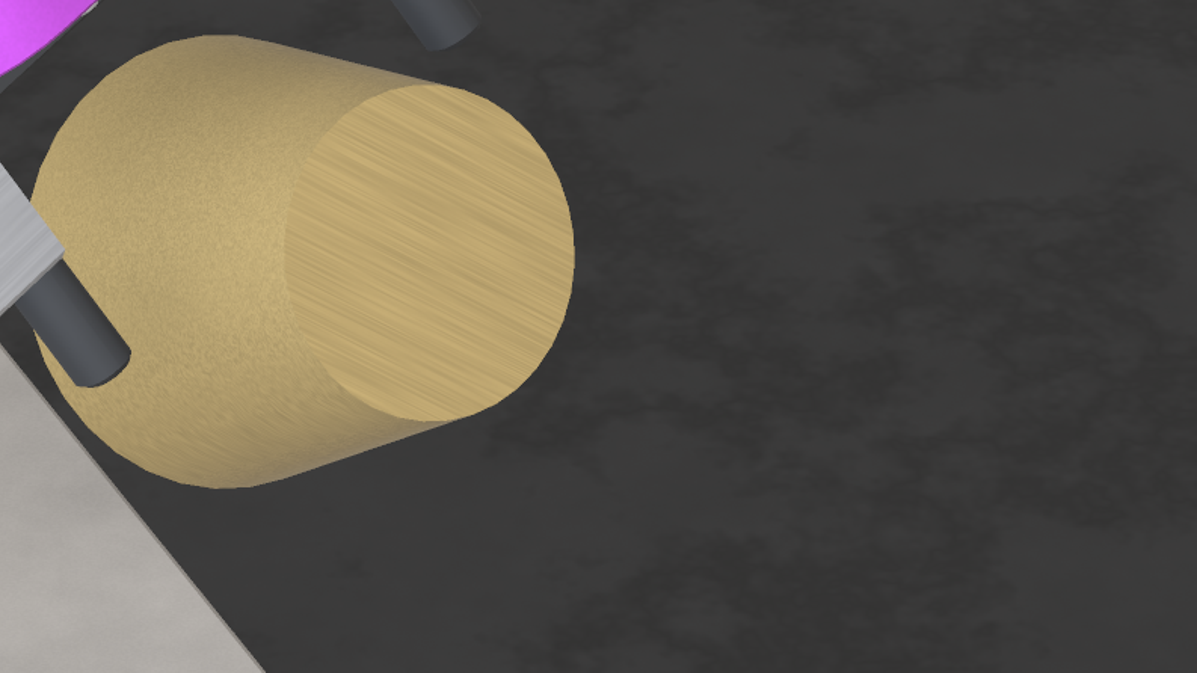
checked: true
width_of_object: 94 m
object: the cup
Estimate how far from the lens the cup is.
1101 mm or so.

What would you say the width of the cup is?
That 94 m doesn't fit this picture. I'd estimate 94 mm.

